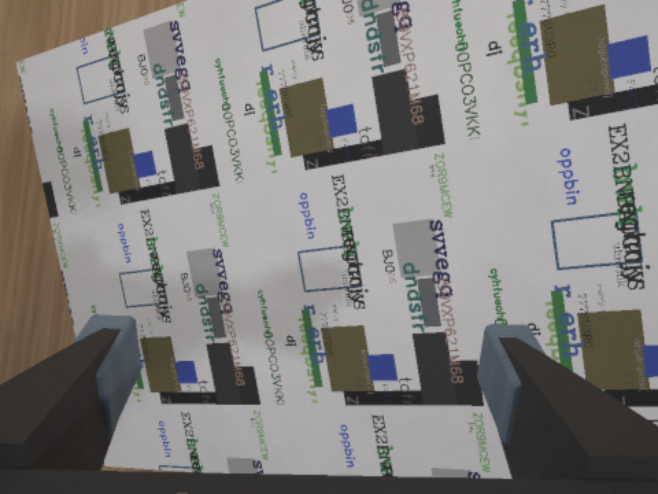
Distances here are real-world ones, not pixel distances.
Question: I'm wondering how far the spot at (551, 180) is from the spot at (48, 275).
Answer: 24.6 cm

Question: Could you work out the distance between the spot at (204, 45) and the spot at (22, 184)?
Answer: roughly 13 cm

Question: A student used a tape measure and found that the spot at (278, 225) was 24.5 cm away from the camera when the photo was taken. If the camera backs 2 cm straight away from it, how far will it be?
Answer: Going by the figure you gave, it's 26.5 cm.

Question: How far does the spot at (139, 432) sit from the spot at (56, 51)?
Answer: I get 18.9 cm.

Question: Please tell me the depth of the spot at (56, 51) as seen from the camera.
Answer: The camera is 27.8 cm from the spot at (56, 51).

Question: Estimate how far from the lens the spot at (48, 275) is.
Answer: The camera is 30.4 cm from the spot at (48, 275).

